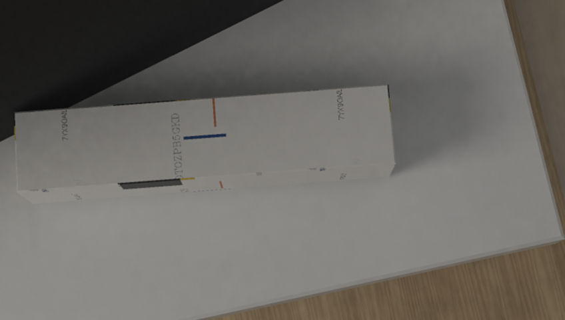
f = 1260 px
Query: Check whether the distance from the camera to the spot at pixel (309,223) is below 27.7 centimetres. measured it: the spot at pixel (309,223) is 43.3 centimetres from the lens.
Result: No.
